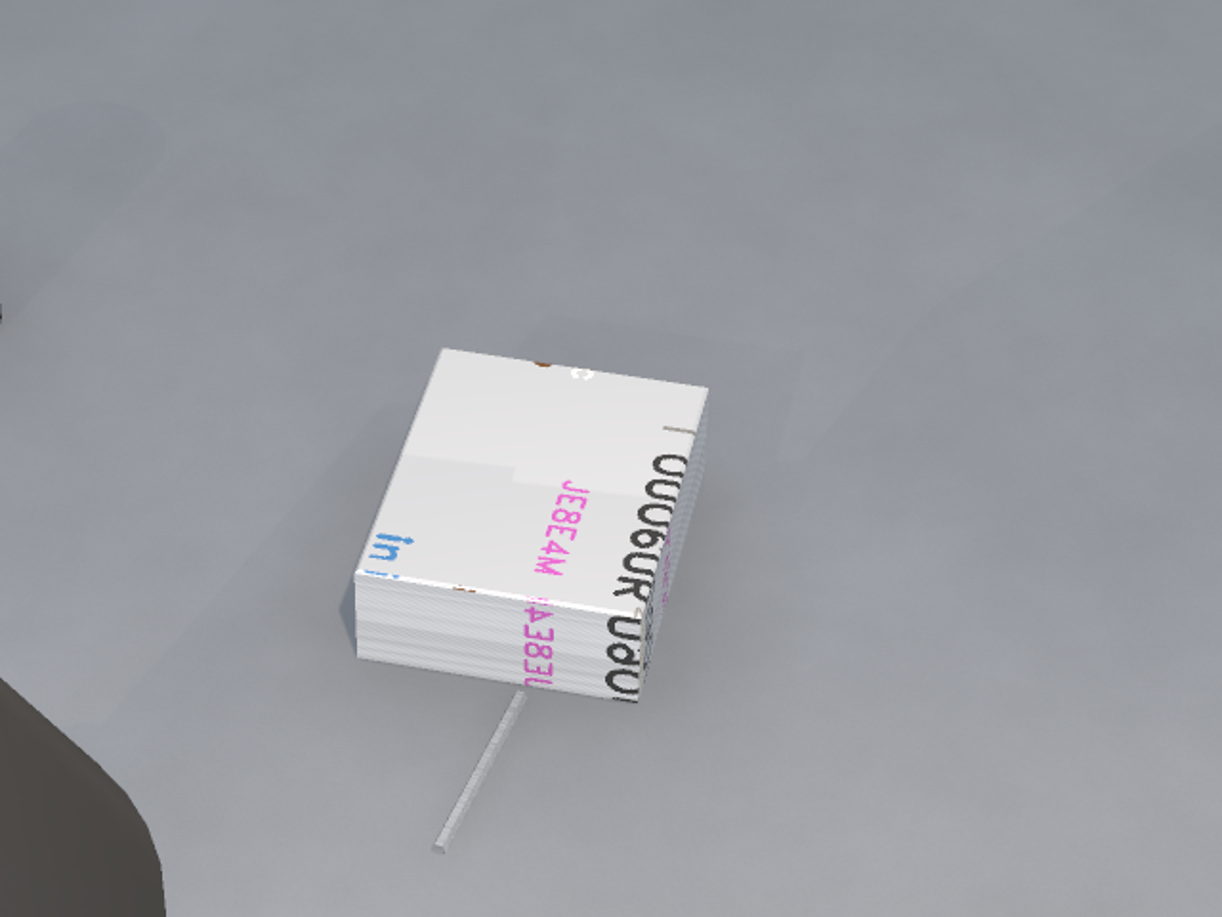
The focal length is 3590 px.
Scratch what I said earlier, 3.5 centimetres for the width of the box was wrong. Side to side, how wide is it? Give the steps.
Distance from the camera ≈ 88.0 cm
Endpoints: (385, 498), (682, 547)
Apparent span = sqrt((682 - 385)^2 + (547 - 498)^2) = 301 px
Actual span = distance from the camera * apparent span / focal length = 88.0 * 301 / 3590 = 7.4 cm
